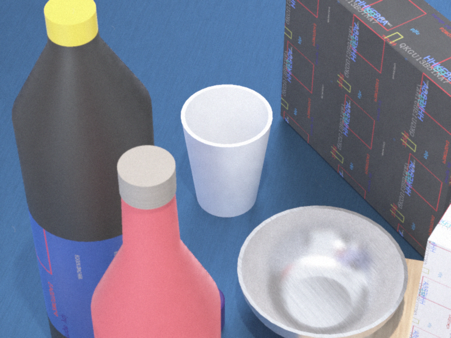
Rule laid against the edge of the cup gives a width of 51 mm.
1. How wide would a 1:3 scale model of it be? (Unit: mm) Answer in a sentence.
That would be 17 mm.
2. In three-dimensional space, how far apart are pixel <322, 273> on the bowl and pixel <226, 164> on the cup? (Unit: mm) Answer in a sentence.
The straight-line distance between pixel <322, 273> on the bowl and pixel <226, 164> on the cup is 91 mm.
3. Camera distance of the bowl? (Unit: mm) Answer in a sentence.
The bowl is at a depth of 723 mm.
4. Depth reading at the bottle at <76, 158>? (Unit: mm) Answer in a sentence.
Along the camera's viewing axis, the bottle at <76, 158> is 544 mm out.
